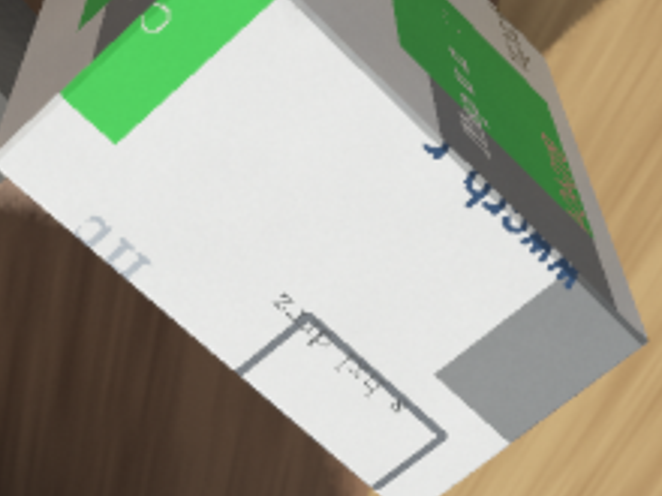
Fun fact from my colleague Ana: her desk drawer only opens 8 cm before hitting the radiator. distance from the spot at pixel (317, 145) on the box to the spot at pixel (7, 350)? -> 14.4 cm
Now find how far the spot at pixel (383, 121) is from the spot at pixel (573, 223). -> 4 cm
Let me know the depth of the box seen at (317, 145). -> 19.7 cm
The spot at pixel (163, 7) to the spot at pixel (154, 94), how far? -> 1.1 cm
